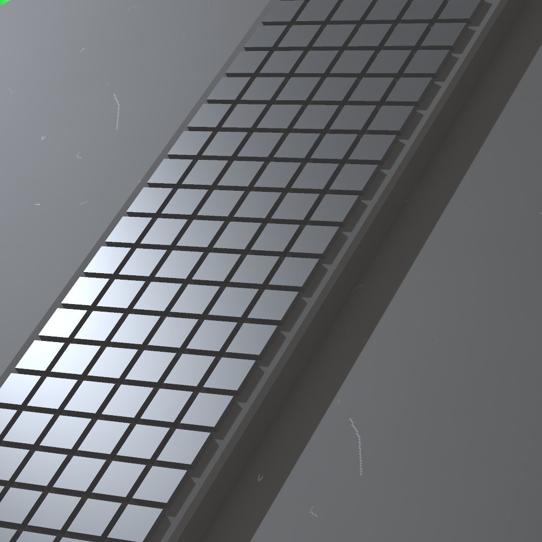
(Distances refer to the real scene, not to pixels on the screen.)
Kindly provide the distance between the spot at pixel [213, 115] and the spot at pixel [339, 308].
14.9 cm

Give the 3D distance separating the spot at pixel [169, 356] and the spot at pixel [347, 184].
10.8 cm

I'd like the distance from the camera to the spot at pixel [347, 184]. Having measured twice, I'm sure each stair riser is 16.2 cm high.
89.2 cm

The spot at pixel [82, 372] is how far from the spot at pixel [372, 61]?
20.3 cm

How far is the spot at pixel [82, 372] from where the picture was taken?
86.3 cm

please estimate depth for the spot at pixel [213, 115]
96.9 cm

